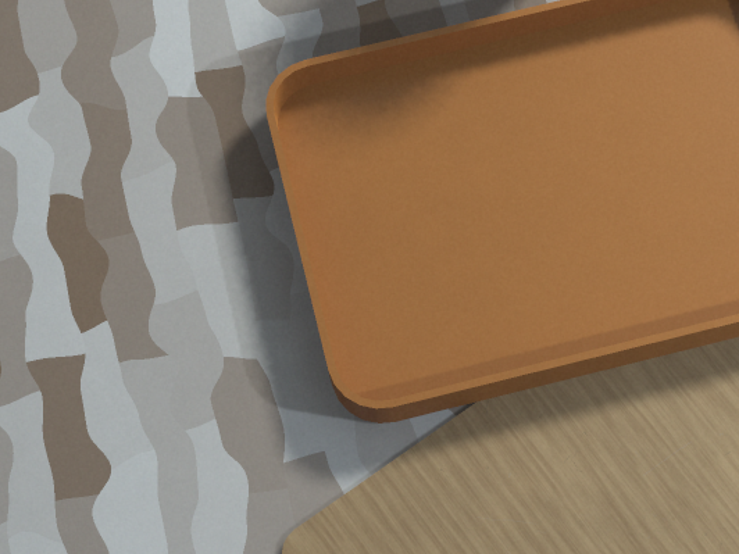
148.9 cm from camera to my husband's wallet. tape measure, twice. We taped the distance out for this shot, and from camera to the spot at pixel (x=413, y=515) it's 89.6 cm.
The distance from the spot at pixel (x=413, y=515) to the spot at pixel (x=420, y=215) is 15.6 cm.
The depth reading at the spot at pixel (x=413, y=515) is 89.6 cm.
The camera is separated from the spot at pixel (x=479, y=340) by 92.2 cm.
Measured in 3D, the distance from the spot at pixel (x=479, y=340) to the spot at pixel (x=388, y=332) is 4.6 cm.
